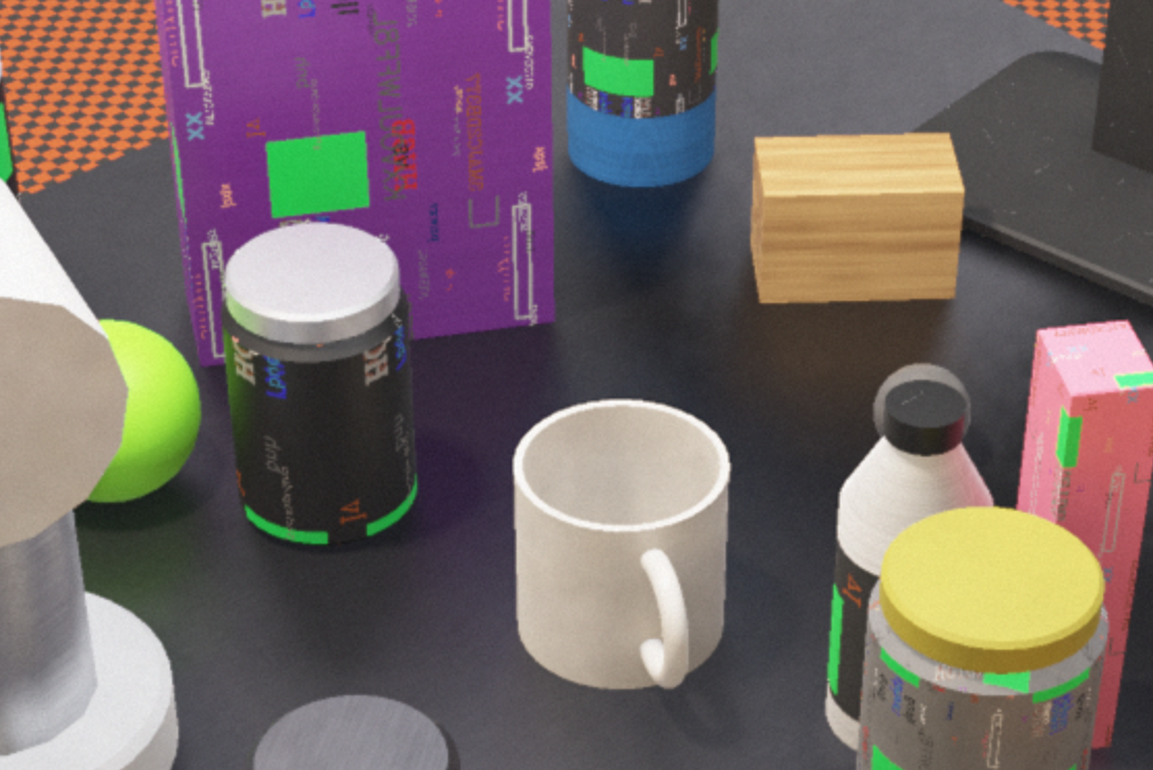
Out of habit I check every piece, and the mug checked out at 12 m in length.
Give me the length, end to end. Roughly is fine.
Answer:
That 12 m doesn't fit this picture. I'd estimate 12 cm.
